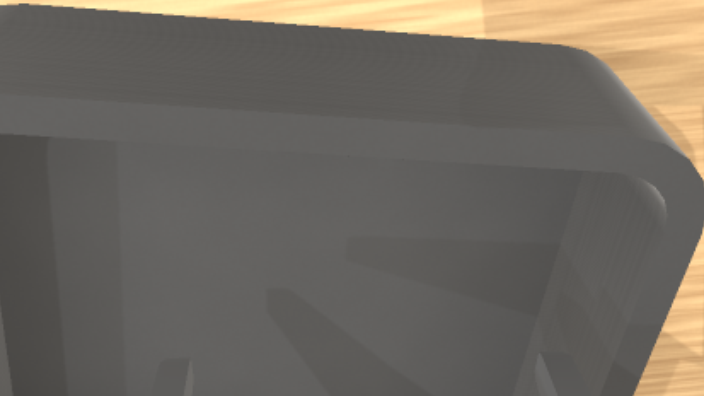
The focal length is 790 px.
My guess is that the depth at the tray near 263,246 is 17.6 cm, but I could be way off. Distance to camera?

around 17.2 cm

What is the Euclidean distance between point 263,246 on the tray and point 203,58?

around 5.4 cm

